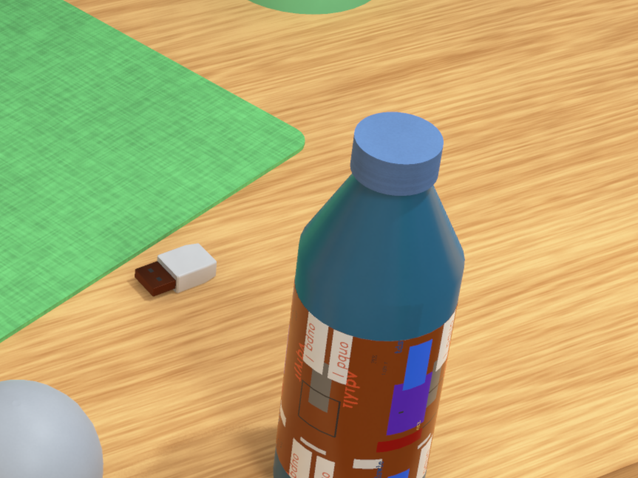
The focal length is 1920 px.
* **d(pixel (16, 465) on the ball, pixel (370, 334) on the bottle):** 12.9 centimeters
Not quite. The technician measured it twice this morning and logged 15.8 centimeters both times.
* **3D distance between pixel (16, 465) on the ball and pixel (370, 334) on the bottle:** 15.8 centimeters
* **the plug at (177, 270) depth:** 99.1 centimeters
